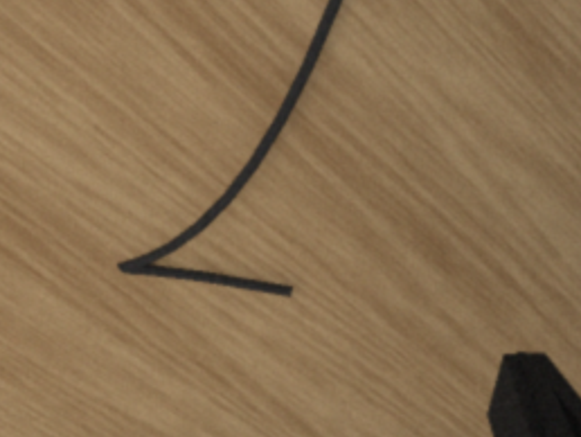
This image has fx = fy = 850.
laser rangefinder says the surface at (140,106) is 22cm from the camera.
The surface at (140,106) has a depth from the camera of 22cm.
